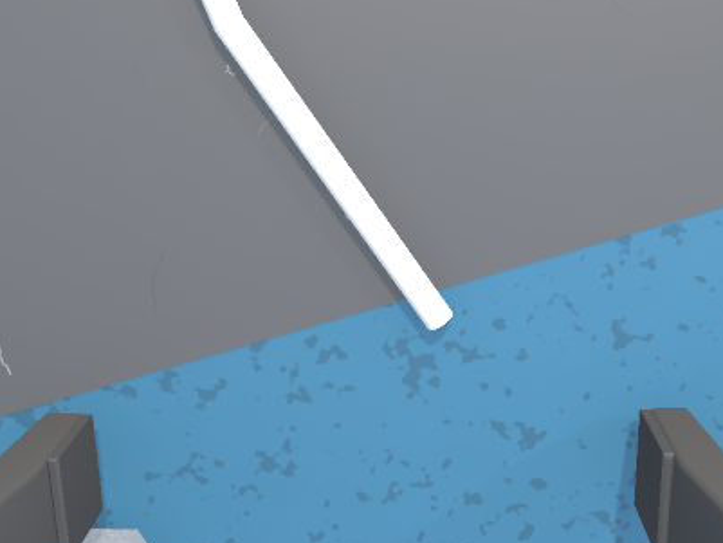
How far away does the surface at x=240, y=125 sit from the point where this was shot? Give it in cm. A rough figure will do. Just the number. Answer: 16
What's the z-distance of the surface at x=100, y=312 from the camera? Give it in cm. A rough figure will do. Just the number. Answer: 17
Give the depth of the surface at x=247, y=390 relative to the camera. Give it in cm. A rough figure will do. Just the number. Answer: 17
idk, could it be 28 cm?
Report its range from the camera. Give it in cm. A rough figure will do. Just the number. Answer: 17
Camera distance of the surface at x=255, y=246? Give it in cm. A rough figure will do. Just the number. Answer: 16
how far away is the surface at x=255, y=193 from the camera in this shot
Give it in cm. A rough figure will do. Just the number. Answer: 16
